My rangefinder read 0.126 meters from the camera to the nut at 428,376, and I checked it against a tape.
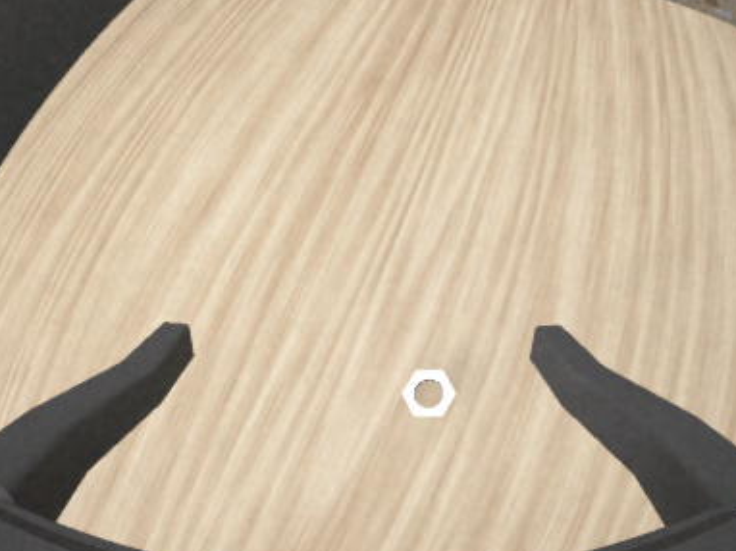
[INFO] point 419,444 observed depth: 0.126 meters.
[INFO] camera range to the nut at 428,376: 0.126 meters.
